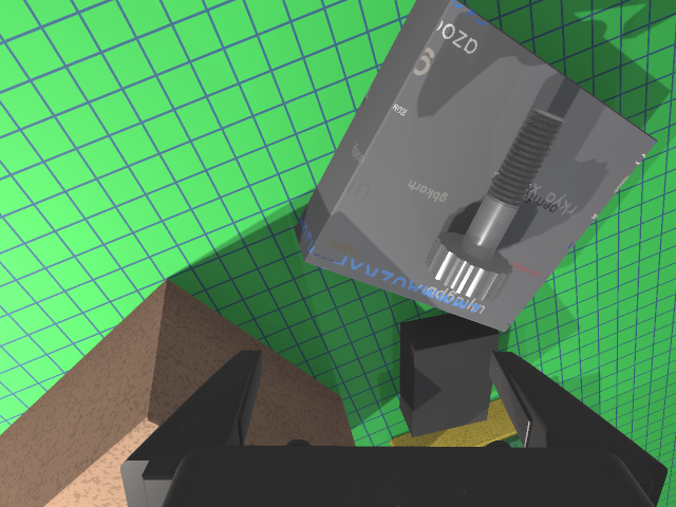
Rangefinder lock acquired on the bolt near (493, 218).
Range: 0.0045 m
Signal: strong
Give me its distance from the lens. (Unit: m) That 0.0045 m doesn't fit this picture. I'd estimate 0.215 m.
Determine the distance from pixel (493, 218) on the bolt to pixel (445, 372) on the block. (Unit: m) 0.132 m
